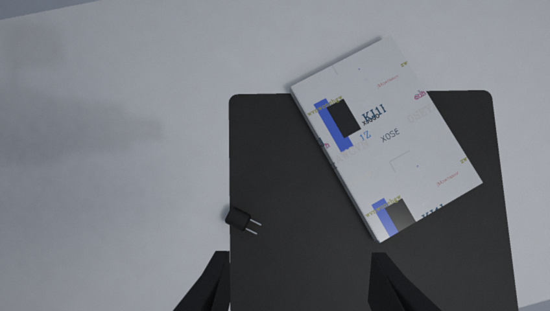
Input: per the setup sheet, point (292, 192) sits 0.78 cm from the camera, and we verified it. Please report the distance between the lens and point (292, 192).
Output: It looks closer to 45.1 cm, so I'd double-check that 0.78 cm.
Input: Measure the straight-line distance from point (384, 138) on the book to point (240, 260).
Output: 25.2 cm
